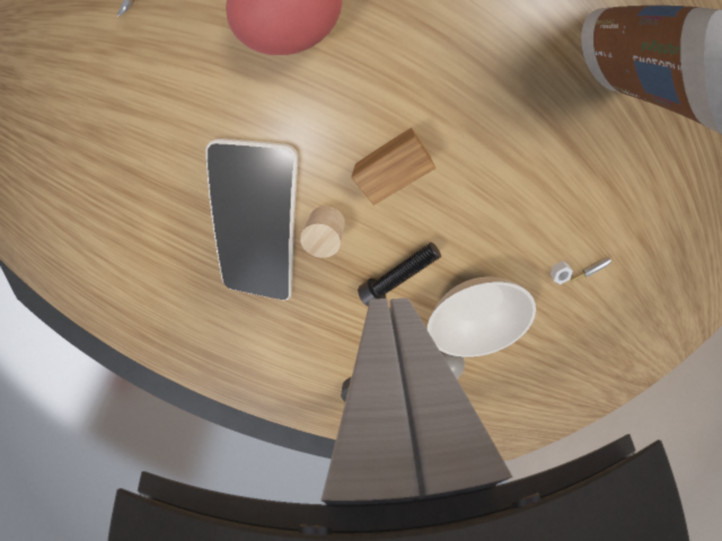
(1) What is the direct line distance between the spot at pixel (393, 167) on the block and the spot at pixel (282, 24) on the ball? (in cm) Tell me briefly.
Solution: 10.6cm
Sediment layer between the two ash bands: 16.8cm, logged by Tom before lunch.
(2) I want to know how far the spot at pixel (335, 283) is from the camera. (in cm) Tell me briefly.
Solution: Around 27.7cm.
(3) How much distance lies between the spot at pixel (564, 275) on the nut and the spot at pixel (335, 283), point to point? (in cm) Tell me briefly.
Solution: Close to 23.1cm.
